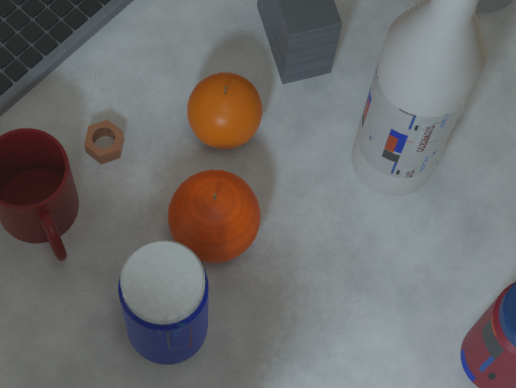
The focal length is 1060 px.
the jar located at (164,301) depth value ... 31.3 in.
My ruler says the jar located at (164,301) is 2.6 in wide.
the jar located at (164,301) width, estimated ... 2.6 in.
